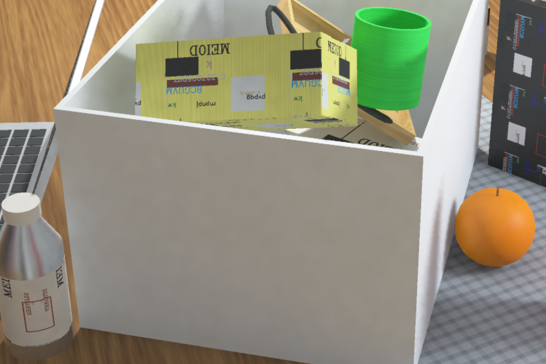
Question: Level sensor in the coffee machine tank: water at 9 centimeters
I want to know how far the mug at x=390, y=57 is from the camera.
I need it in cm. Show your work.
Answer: Real span ~ 6.3 cm
Endpoints: (356, 54), (425, 64)
Span in pixels = sqrt((425 - 356)**2 + (64 - 54)**2) = 70 px
Focal length ~ 1190 px
Depth = focal length * real span / span in pixels = 1190 * 6.3 / 70 = 107.1 cm
